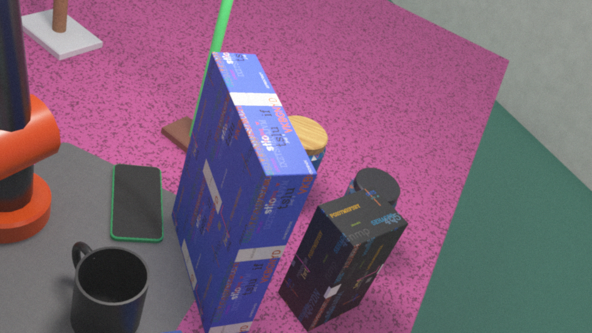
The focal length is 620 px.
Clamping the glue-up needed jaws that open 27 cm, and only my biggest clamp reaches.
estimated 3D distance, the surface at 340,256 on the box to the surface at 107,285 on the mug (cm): 27.9
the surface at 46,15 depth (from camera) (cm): 109.5
